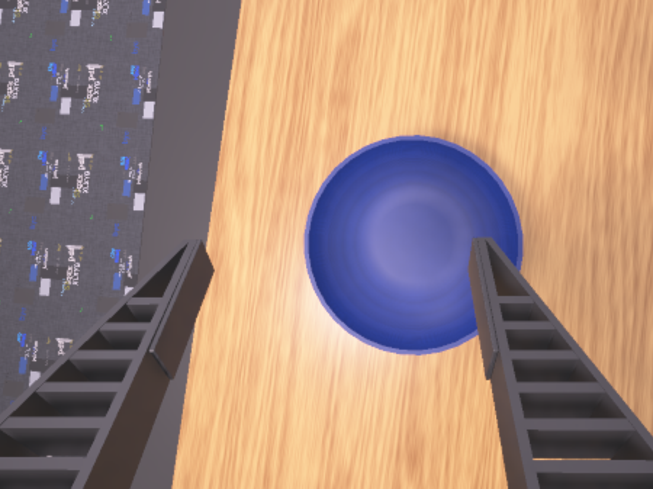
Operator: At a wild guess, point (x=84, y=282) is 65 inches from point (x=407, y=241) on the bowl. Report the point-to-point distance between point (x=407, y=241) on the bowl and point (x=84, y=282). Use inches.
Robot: approximately 51.4 inches
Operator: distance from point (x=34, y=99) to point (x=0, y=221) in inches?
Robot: approximately 14.7 inches
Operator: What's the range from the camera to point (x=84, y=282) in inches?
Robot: approximately 55 inches
